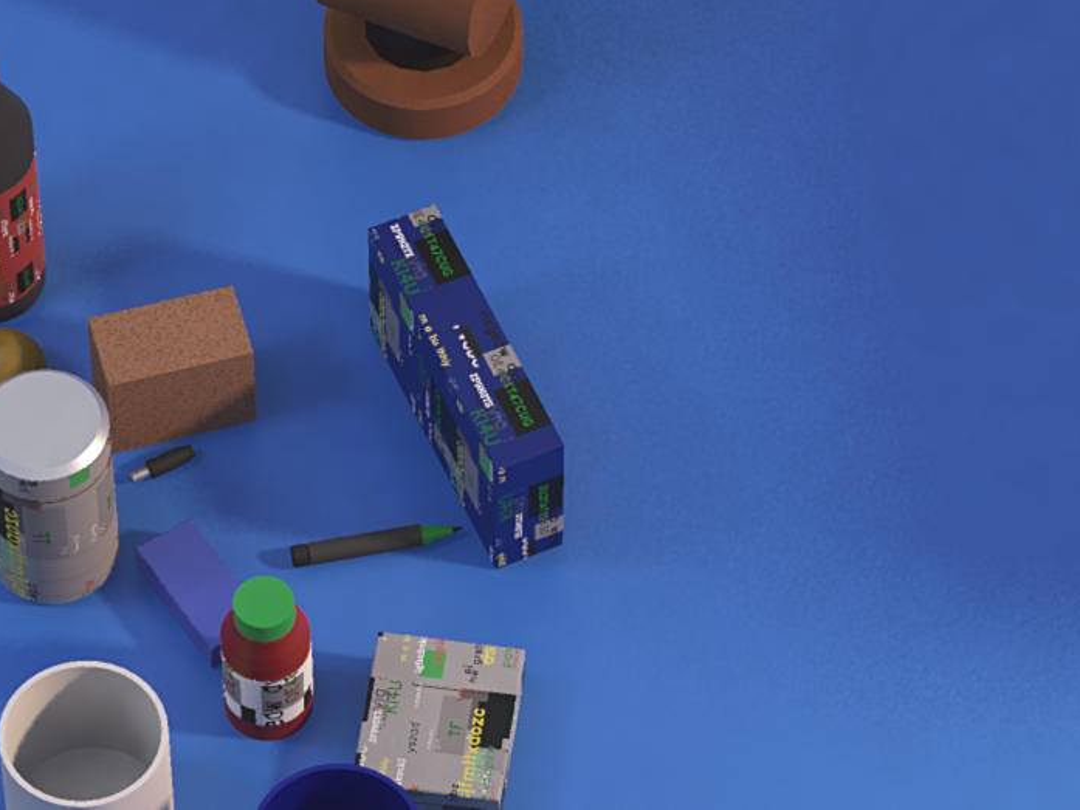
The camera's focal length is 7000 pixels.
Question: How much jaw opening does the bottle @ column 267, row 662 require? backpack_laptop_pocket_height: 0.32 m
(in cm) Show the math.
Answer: Distance ~ 344.5 cm
Edge pixels: (222, 660), (311, 656)
Apparent span = sqrt((311 - 222)**2 + (660 - 656)**2) = 89 px
True span = distance * apparent span / focal length = 344.5 * 89 / 7000 = 4.4 cm
